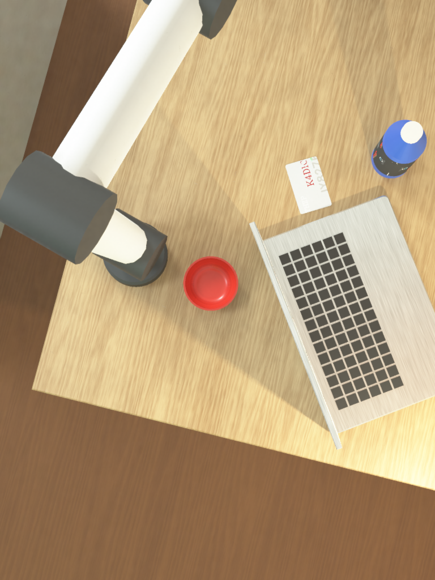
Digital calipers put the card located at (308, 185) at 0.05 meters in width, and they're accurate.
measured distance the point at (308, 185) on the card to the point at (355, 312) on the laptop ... 0.21 meters
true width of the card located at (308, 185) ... 0.05 meters
